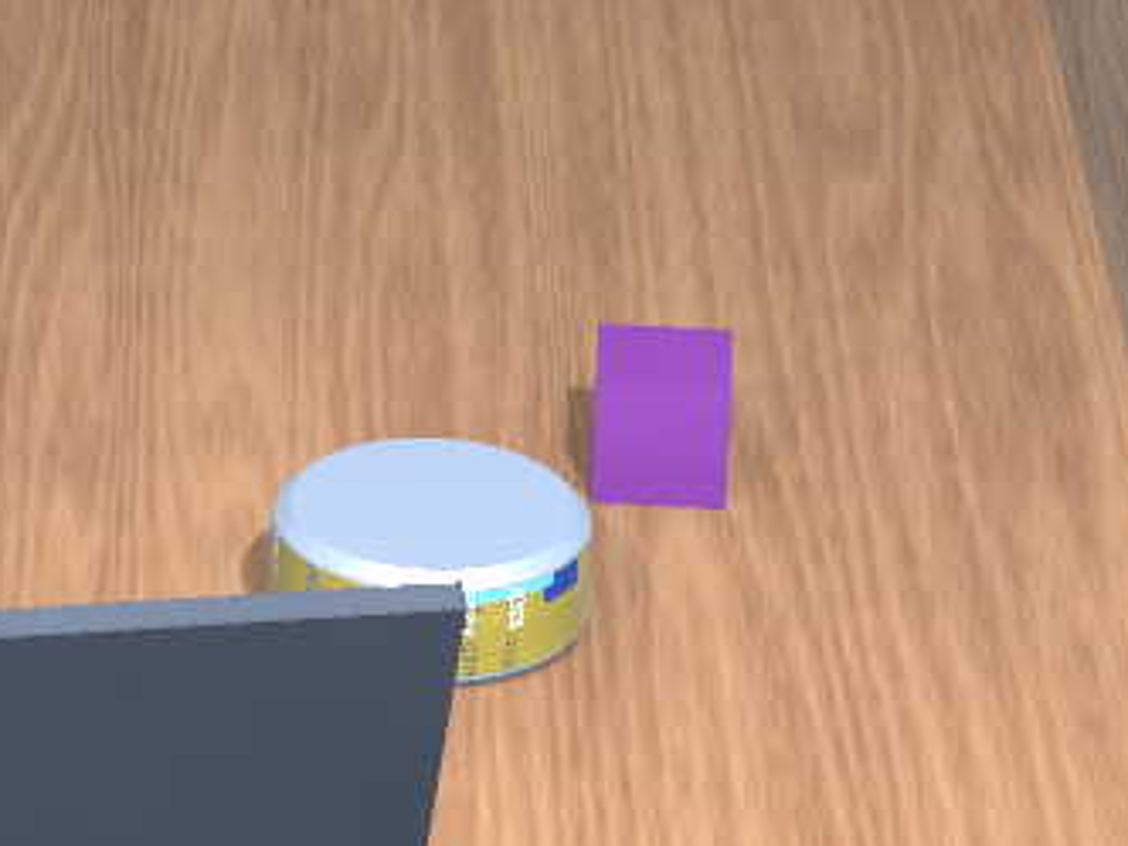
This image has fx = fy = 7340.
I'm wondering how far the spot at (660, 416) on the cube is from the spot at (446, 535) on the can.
Close to 0.11 meters.
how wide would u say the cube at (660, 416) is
Around 0.04 meters, I'd say.
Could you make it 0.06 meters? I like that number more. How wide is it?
I'd say 0.04 meters.
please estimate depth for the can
Depth: 1.94 meters.
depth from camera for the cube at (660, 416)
I'd estimate 2.03 meters.
